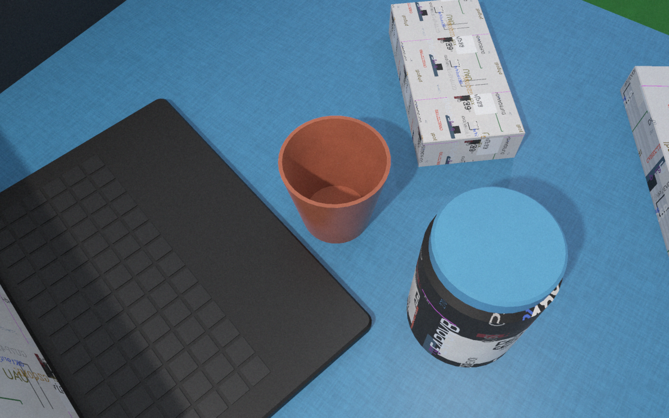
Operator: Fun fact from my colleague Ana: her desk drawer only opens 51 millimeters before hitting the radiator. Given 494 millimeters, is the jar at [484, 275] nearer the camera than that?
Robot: yes
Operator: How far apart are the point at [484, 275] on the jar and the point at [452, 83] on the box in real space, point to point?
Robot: It's about 247 millimeters.
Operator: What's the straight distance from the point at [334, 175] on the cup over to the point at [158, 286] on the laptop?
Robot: They're about 174 millimeters apart.
